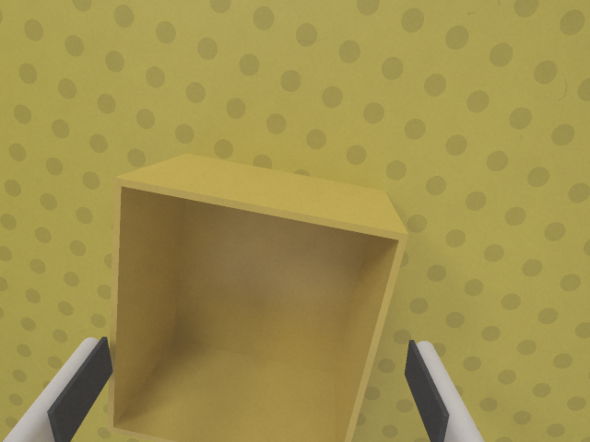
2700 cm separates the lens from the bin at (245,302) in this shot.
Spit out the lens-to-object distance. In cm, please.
That 2700 cm doesn't fit this picture. I'd estimate 20.1 cm.
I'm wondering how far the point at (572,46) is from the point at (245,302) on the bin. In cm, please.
18.4 cm
